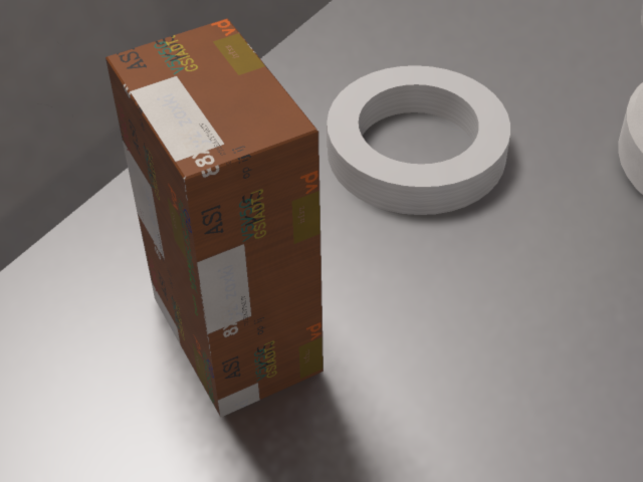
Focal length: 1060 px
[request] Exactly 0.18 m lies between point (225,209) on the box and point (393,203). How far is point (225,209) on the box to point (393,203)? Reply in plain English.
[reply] Straight line: 0.18 m.
